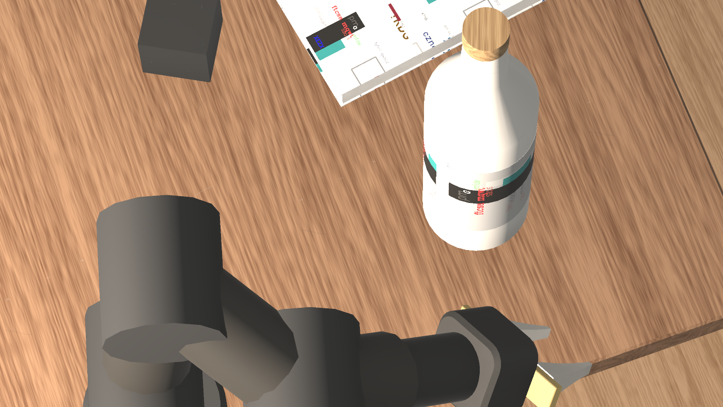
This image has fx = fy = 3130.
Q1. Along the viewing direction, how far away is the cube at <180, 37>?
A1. Approximately 2.23 metres.

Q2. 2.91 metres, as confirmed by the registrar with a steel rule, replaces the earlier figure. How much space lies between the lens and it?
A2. 2.91 metres.

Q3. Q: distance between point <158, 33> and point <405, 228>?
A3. Approximately 0.29 metres.

